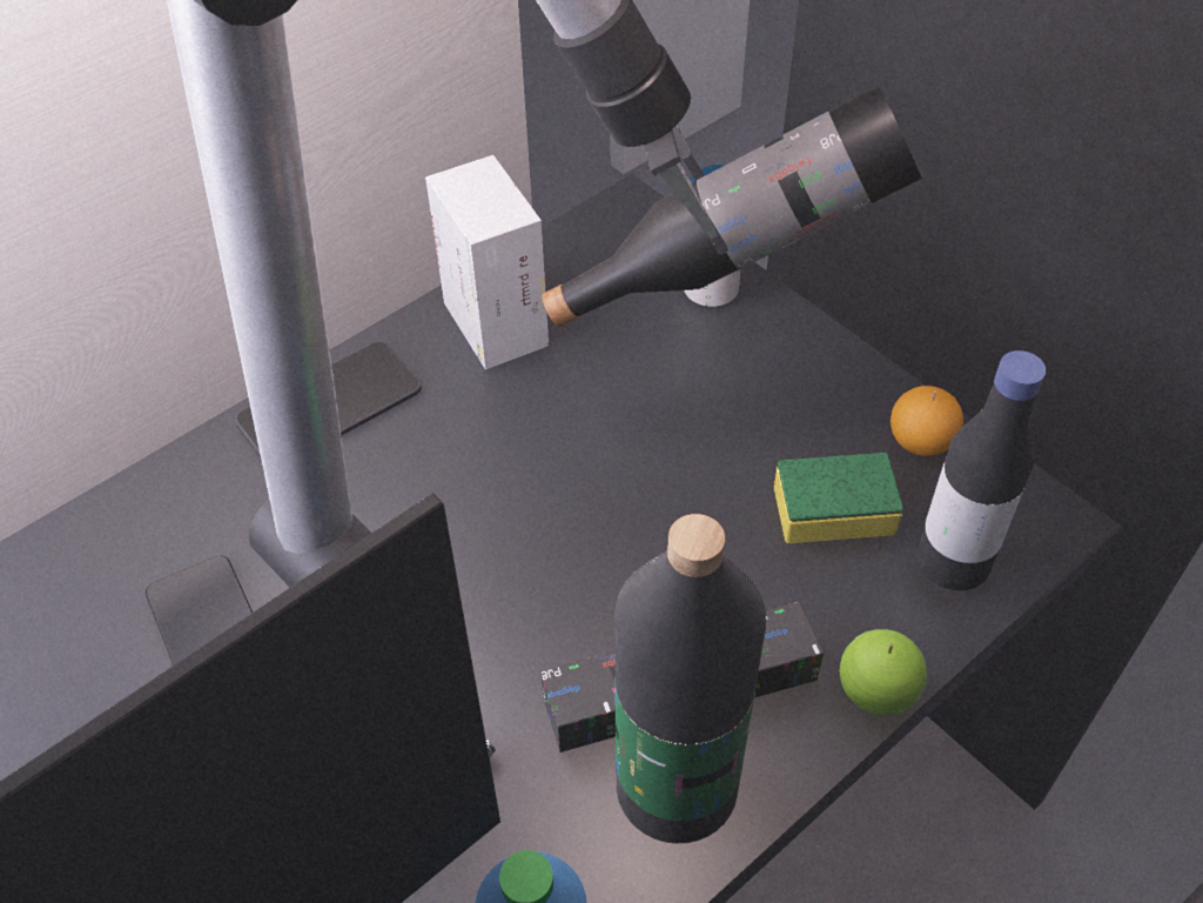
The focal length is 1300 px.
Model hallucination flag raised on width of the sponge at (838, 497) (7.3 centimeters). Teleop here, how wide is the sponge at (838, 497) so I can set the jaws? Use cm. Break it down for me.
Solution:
Depth ≈ 106.1 cm
Endpoints: (835, 457), (842, 539)
Size in the image = √((842 − 835)² + (539 − 457)²) = 82 px
Real size = depth × size in the image ÷ focal length = 106.1 × 82 ÷ 1300 = 6.7 cm
